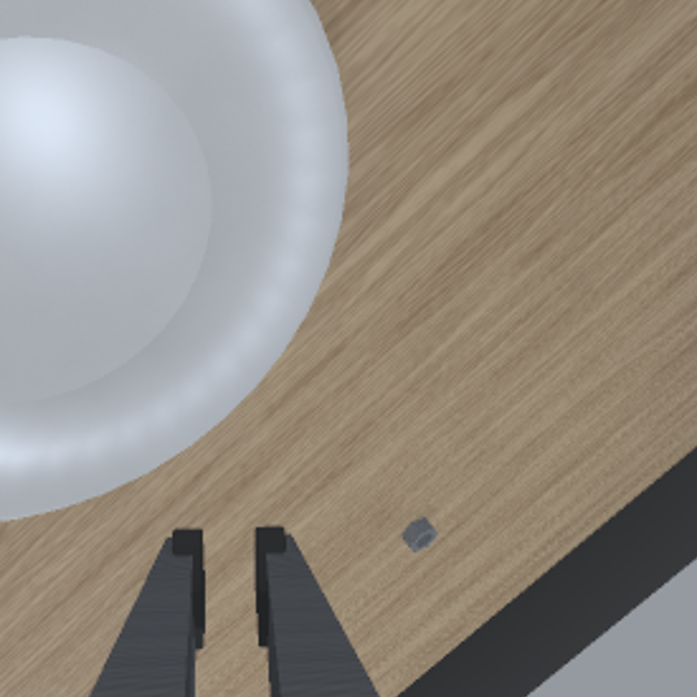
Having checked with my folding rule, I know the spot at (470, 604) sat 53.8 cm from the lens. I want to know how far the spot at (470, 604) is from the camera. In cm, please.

53.8 cm

